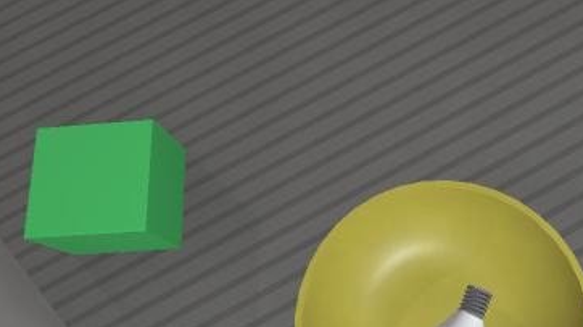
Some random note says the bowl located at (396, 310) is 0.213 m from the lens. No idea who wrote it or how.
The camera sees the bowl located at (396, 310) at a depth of 0.245 m.
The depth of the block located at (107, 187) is 0.256 m.
